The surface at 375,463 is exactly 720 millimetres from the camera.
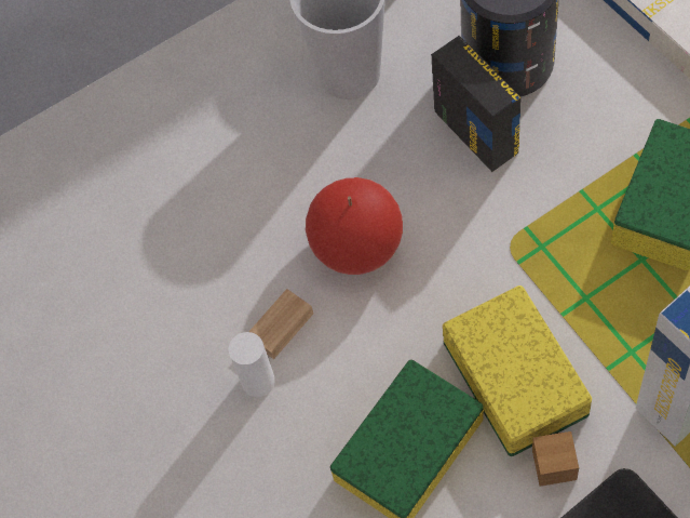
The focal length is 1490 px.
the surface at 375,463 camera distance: 720 millimetres
